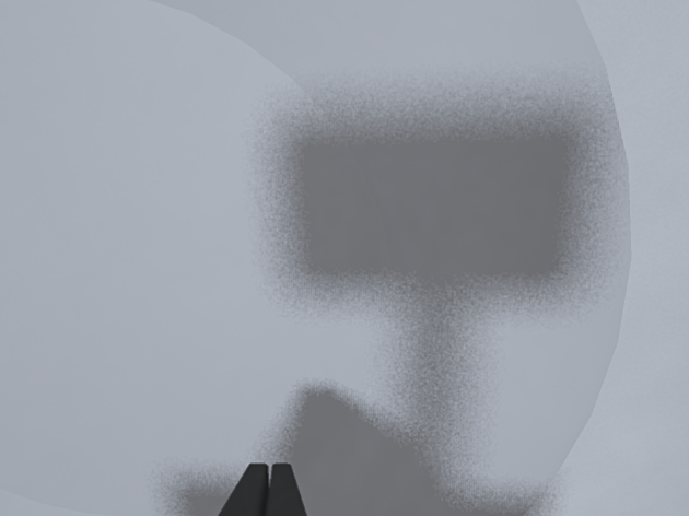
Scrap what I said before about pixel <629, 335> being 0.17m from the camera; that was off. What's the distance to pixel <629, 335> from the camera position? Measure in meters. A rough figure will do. around 0.19m
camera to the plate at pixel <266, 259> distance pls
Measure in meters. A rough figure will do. around 0.17m
